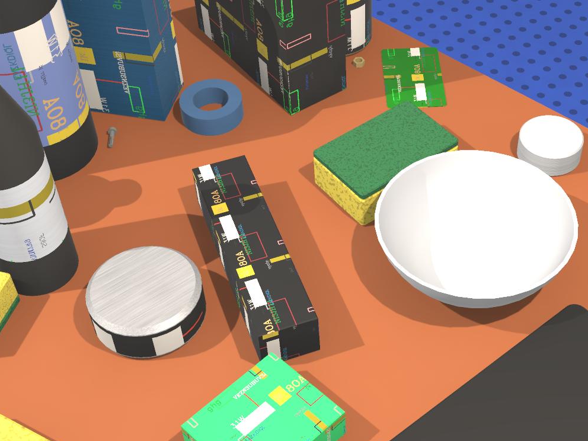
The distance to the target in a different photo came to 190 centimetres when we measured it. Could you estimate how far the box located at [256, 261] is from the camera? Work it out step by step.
Real size ≈ 4.9 cm
Opposite edges: (224, 271), (285, 247)
Apparent size = sqrt((285 - 224)^2 + (271 - 247)^2) = 66 px
Focal length ≈ 1030 px
Depth = focal length * real size / apparent size = 1030 * 4.9 / 66 = 76.5 cm
